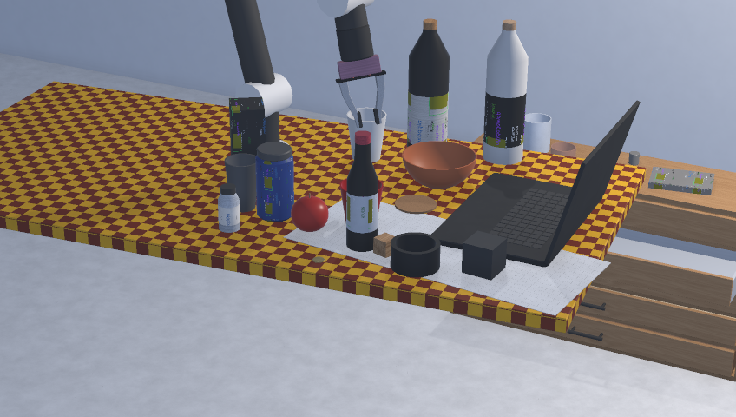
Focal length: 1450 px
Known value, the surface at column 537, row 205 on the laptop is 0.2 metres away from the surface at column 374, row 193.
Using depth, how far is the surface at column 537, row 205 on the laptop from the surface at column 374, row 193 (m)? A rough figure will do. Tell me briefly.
Straight line: 0.2 metres.
